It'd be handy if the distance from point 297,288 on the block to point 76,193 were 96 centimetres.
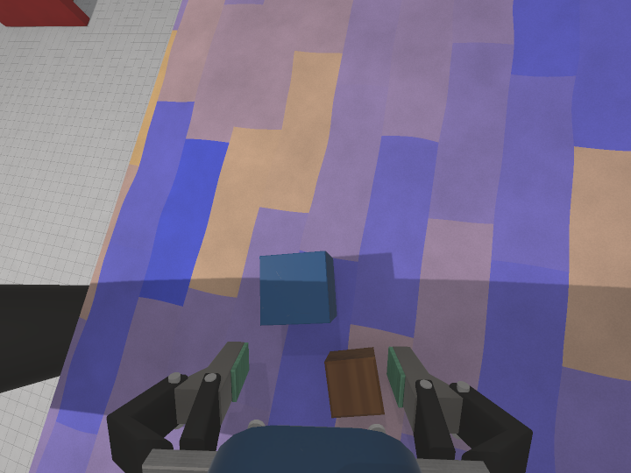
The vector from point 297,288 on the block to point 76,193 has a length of 128 centimetres.
